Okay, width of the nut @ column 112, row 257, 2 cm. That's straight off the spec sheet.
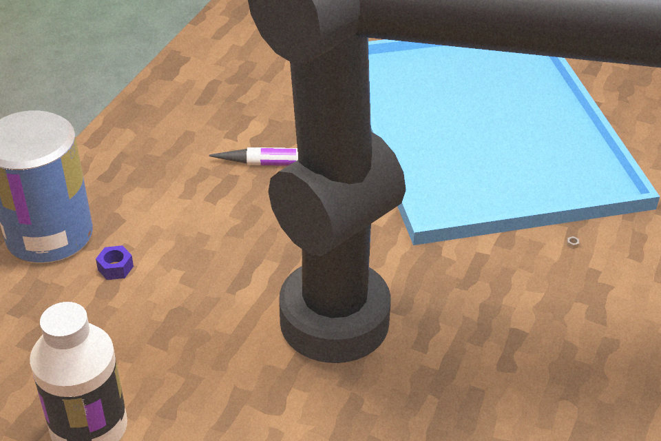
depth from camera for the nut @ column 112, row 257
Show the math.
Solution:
Physical size: about 2.0 cm (your figure)
Endpoints: (96, 264), (132, 260)
Size in pixels = sqrt((132 - 96)^2 + (264 - 260)^2) = 36 px
Focal length: about 1050 px
Distance from the camera = focal length * physical size / size in pixels = 1050 * 2.0 / 36 = 58.3 cm
